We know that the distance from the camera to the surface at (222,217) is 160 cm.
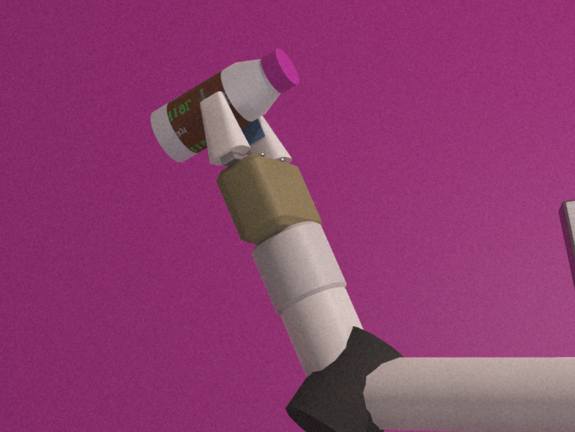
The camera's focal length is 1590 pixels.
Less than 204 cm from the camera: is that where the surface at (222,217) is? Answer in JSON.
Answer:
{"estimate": true}
